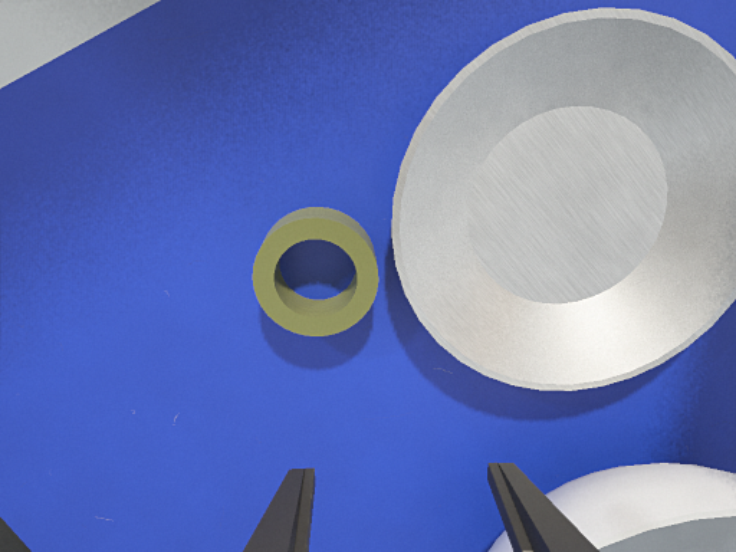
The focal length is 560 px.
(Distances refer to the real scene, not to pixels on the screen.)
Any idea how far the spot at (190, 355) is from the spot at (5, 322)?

About 3 in apart.

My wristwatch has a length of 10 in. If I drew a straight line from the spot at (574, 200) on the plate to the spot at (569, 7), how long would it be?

roughly 2.8 in

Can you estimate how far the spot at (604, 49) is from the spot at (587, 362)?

Just about 4.8 in.

